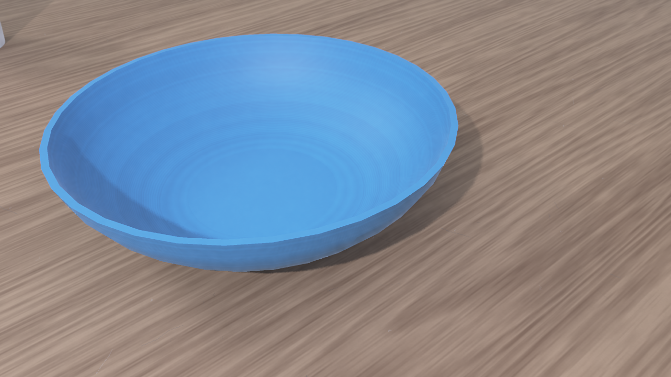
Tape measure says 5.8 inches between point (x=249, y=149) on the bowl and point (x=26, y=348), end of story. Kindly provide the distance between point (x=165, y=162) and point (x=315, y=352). It comes to 5.5 inches.
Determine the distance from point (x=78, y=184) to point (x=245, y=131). Straight line: 4.1 inches.
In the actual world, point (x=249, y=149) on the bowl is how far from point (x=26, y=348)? I get 5.8 inches.
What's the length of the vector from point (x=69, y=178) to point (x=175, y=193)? I get 2.1 inches.
